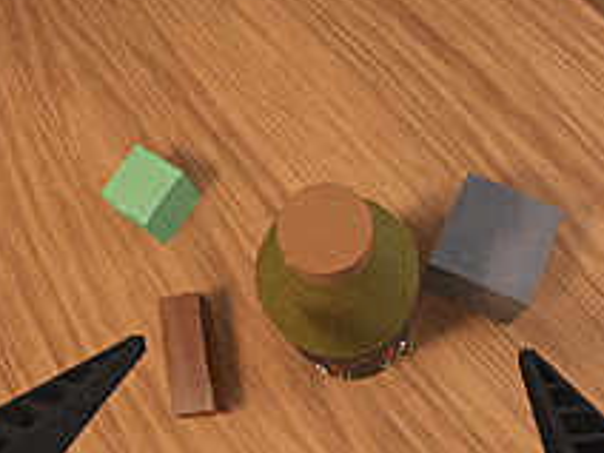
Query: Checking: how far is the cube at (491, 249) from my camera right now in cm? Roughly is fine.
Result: 27 centimetres.
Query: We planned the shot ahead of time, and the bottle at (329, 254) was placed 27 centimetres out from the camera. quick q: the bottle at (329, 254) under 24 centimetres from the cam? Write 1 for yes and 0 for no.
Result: 0
